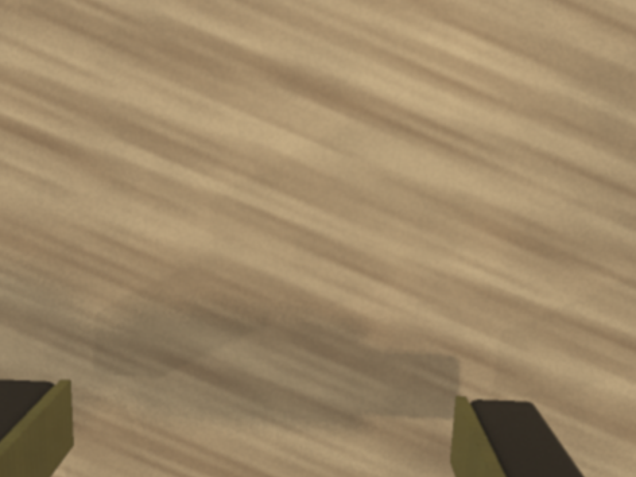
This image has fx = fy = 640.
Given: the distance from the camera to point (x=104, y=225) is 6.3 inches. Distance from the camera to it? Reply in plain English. 6.3 inches.
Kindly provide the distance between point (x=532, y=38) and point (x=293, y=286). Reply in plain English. I get 3.3 inches.
